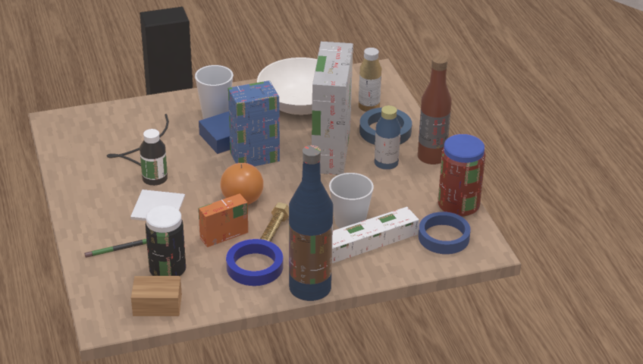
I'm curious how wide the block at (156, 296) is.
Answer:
0.09 meters
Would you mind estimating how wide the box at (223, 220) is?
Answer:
0.09 meters
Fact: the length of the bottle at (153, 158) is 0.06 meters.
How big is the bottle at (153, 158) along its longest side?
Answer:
0.06 meters
